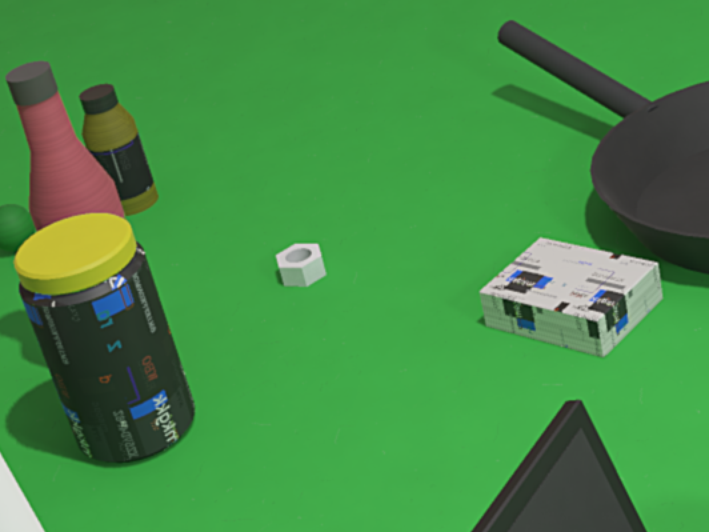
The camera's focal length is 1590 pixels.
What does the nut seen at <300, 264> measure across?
3.1 centimeters

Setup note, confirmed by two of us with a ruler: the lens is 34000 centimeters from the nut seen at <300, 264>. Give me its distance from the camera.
It looks closer to 116.1 centimeters, so I'd double-check that 34000 centimeters.

